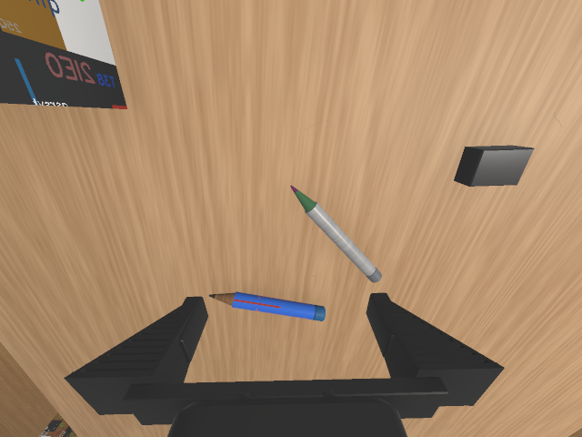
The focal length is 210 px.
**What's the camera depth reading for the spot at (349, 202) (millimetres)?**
164 mm

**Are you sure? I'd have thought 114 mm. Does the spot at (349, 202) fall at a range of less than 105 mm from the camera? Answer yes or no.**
no

